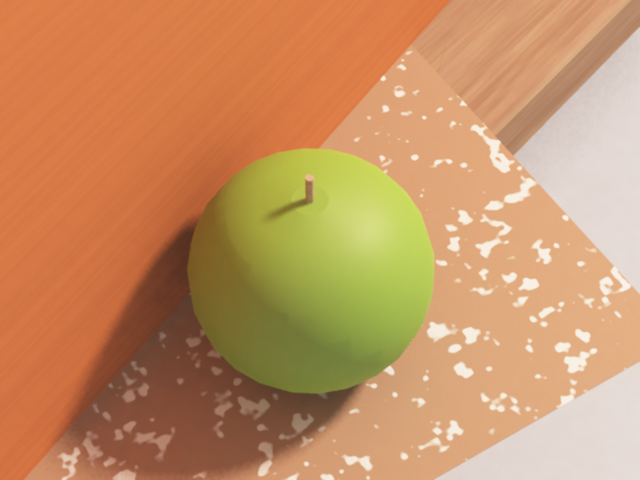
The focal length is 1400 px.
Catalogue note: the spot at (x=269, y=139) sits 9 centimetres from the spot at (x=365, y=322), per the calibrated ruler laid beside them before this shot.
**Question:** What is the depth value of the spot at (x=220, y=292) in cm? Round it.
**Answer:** 39

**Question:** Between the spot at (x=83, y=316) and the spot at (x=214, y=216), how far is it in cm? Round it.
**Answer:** 5

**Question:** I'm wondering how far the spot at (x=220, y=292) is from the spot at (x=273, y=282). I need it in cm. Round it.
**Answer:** 2

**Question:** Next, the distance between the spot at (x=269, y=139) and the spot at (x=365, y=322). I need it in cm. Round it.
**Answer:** 9

